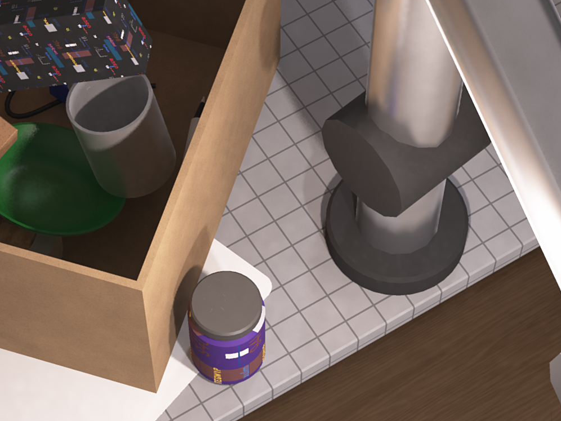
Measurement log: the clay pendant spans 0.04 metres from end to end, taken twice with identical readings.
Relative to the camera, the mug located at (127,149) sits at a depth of 1.66 metres.
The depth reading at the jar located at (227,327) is 1.61 metres.
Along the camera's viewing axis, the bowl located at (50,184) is 1.75 metres out.
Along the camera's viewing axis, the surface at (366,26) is 1.9 metres out.
